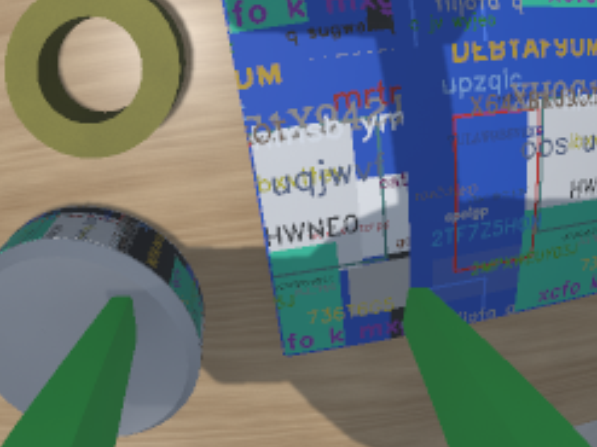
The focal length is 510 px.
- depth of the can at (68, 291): 14.1 cm
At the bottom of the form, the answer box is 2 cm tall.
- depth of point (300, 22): 14.3 cm
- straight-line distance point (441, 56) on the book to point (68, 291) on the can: 13.7 cm
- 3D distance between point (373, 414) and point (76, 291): 14.7 cm
